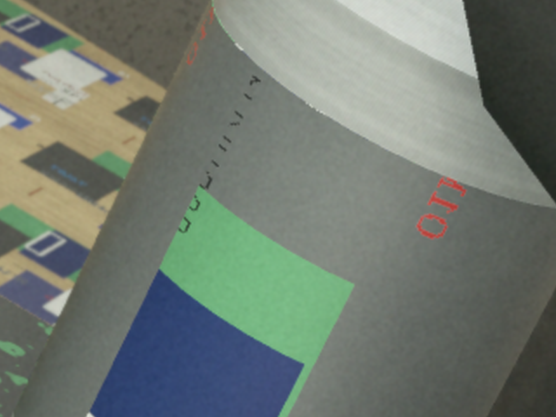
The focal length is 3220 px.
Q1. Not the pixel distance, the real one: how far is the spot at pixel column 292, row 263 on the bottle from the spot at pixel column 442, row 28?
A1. 3.9cm

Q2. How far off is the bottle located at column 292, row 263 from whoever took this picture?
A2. 43.8cm

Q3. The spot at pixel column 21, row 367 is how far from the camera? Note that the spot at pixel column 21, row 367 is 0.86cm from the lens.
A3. Roughly 53.2cm. The 0.86cm figure must have the wrong number or unit.

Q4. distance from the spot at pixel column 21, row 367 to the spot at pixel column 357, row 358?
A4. 10.5cm

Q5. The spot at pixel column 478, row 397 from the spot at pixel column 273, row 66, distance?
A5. 5.7cm

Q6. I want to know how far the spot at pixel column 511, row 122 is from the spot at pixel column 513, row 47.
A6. 1.6cm

